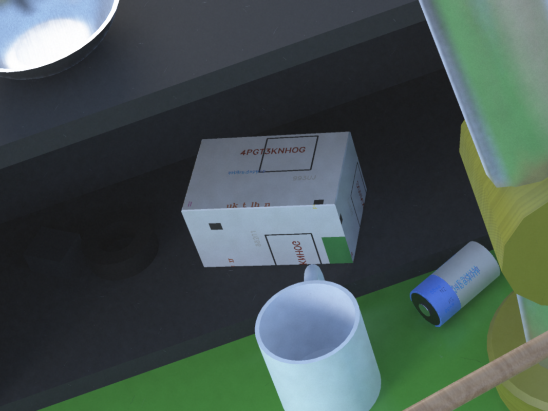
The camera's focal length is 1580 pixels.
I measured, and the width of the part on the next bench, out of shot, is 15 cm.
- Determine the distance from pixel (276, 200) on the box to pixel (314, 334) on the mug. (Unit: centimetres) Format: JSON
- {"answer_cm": 10.2}
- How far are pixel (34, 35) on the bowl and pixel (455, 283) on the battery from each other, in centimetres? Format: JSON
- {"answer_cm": 34.6}
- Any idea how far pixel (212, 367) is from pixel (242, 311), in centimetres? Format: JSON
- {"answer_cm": 4.7}
